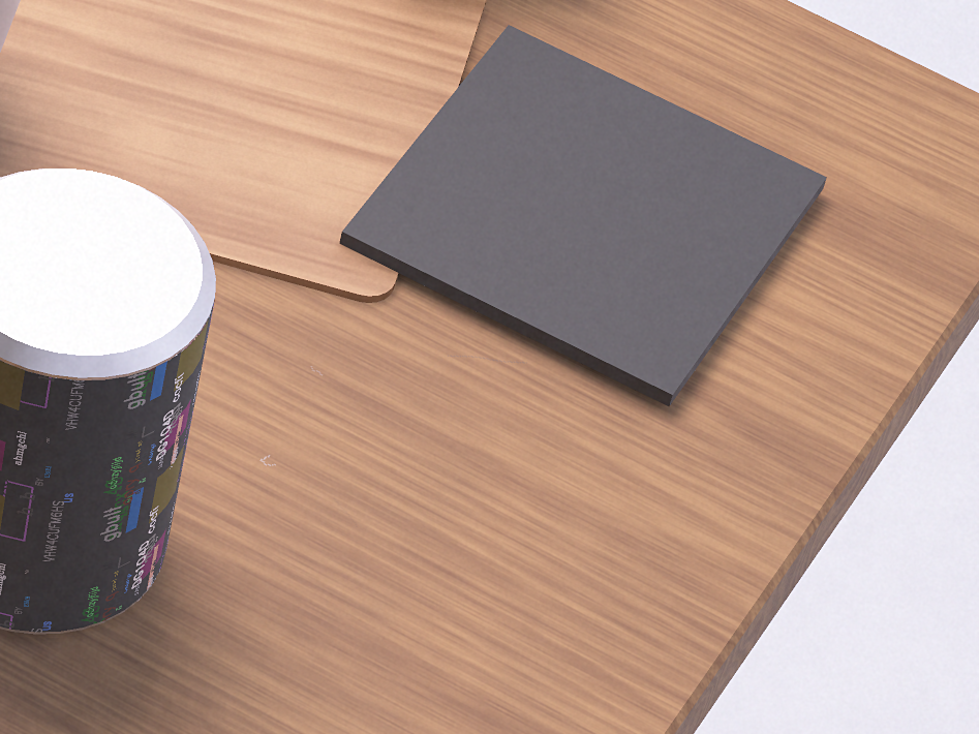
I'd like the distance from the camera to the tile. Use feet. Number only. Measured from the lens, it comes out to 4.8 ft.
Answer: 4.8
